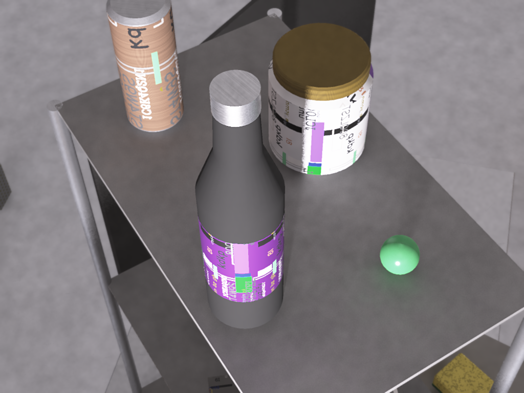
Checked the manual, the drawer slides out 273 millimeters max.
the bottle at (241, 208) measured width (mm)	58
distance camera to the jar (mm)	678
